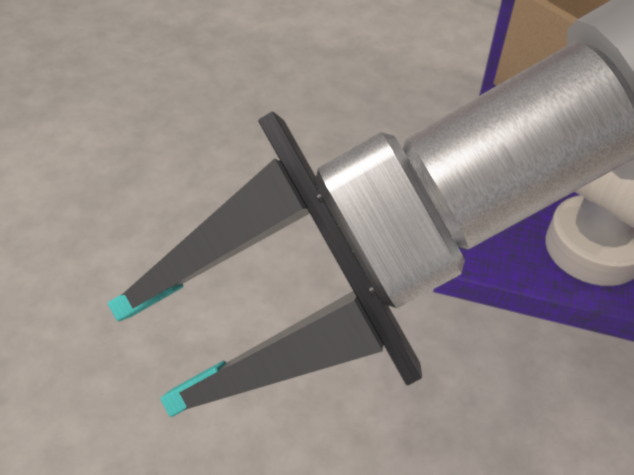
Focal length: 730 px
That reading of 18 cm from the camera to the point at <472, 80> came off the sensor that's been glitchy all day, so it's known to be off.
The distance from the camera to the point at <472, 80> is 199.1 cm.
